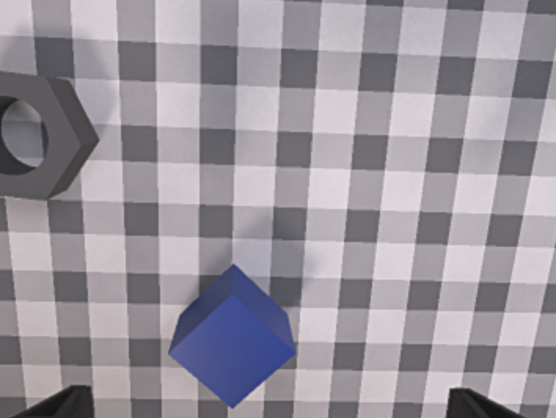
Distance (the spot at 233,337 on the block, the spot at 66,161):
7.8 centimetres
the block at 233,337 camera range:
15.2 centimetres
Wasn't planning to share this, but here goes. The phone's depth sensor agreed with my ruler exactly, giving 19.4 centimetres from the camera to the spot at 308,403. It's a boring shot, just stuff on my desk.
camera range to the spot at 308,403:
19.4 centimetres
